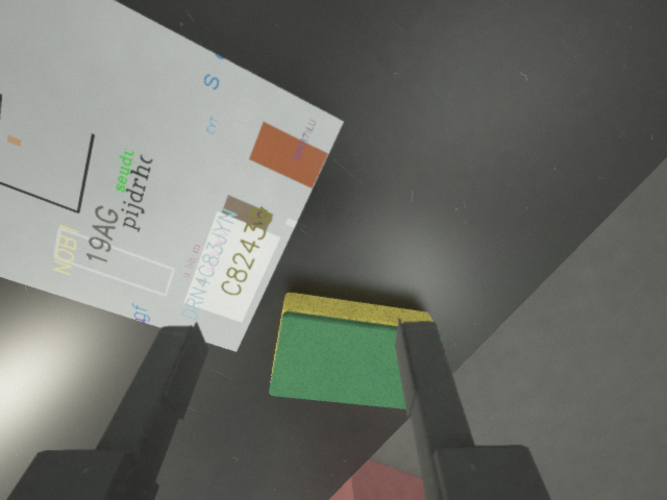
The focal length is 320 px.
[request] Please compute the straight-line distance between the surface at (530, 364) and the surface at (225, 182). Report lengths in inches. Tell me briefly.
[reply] ~49.4 in
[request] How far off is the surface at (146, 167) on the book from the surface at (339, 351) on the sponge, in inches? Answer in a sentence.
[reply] My estimate is 6 in.
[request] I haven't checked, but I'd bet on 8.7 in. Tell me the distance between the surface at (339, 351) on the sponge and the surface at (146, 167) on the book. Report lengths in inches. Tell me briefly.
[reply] About 6 in apart.
